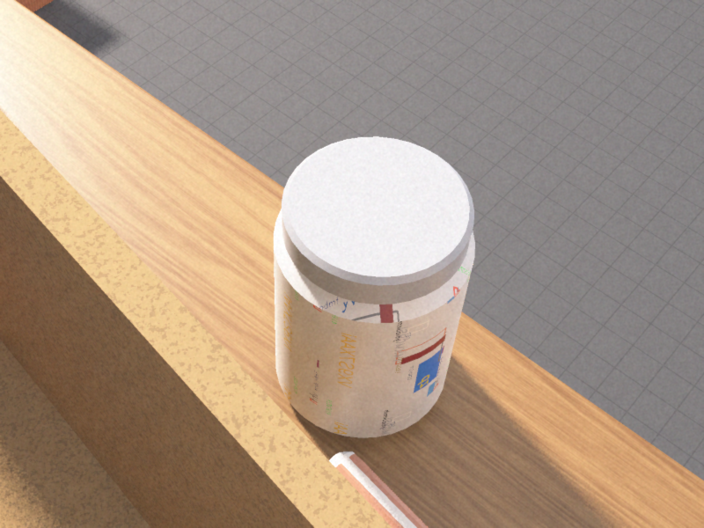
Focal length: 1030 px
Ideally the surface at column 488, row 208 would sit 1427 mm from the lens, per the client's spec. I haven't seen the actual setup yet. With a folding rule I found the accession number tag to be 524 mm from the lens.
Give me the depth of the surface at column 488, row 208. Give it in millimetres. 1351 mm
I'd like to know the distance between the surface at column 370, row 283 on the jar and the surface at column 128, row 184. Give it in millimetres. 203 mm
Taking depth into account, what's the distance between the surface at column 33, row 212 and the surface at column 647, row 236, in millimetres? 1166 mm
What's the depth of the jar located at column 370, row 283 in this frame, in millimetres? 336 mm
